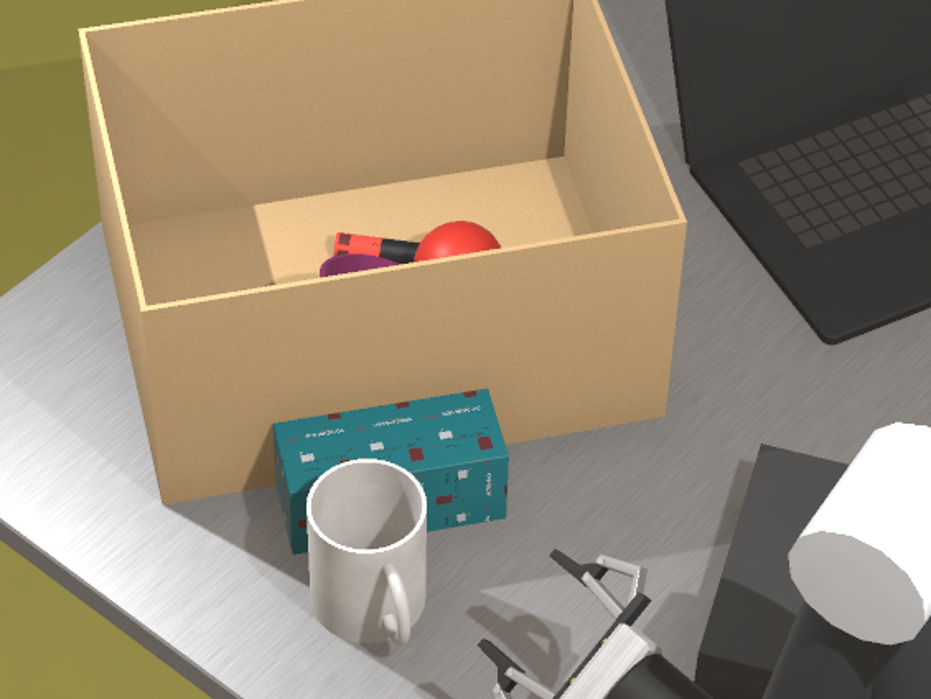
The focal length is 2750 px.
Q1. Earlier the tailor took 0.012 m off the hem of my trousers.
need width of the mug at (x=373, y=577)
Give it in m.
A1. 0.08 m

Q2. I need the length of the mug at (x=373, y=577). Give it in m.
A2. 0.14 m

